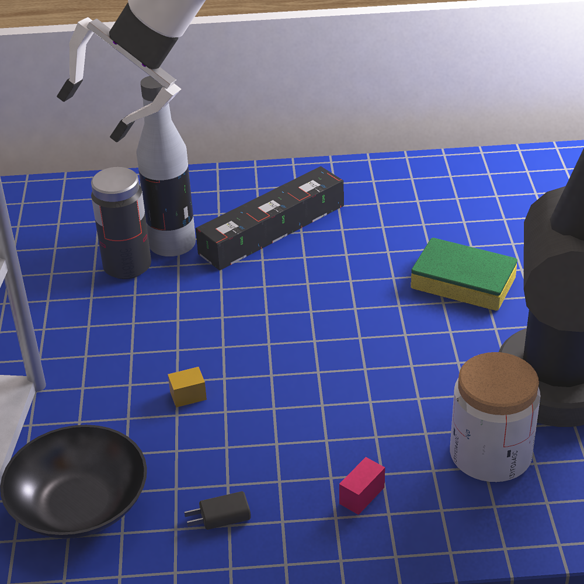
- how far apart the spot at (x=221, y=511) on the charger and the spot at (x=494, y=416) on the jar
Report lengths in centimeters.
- approx. 28 centimetres
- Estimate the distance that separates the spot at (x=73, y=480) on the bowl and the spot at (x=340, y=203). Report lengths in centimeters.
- approx. 55 centimetres
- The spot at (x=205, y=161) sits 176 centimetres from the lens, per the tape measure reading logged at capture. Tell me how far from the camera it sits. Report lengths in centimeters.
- 176 centimetres
